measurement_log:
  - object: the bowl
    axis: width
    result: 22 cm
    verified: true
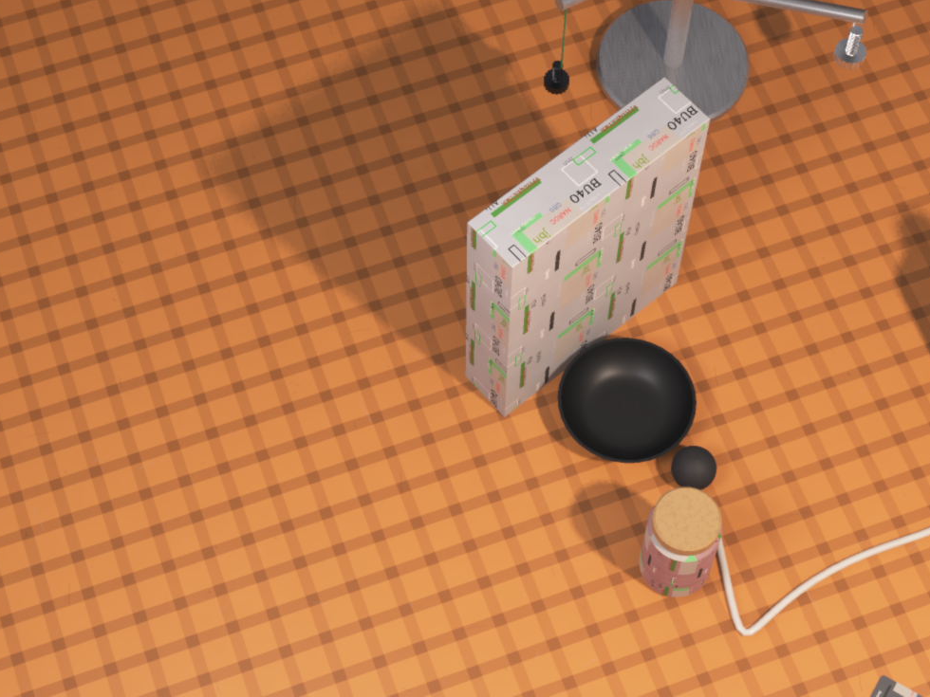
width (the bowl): 22 cm
